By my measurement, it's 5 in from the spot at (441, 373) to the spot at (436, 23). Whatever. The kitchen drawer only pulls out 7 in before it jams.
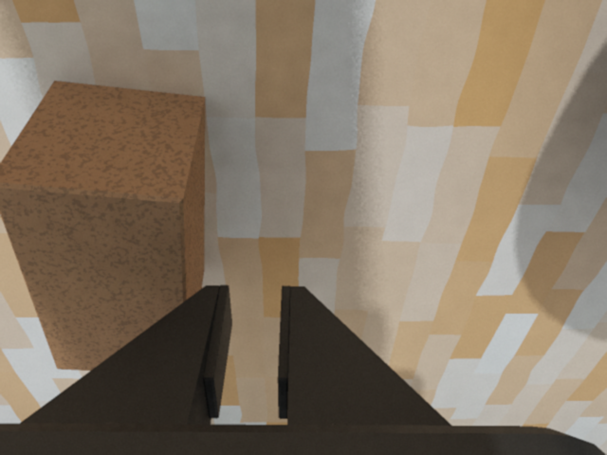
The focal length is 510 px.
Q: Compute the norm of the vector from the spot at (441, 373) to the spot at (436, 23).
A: 5 in
